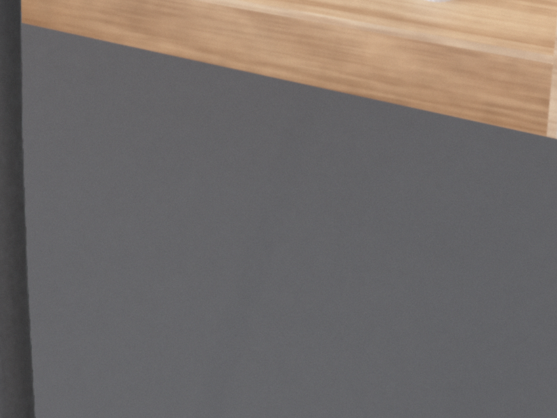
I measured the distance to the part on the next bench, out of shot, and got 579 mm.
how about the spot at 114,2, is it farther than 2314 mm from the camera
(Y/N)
N

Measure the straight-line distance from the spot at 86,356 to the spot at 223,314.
57 mm

